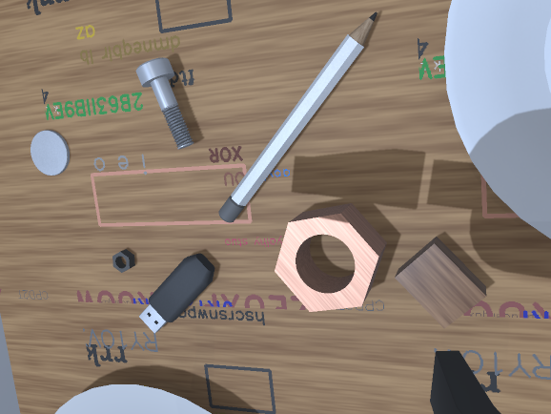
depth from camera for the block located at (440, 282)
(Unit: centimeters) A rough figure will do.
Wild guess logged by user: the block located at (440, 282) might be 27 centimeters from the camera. 21
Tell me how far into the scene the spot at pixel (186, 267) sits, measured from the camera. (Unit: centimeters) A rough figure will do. 25
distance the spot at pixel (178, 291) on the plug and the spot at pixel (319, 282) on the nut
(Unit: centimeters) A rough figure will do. 7
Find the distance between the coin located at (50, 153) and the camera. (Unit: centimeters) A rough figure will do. 28
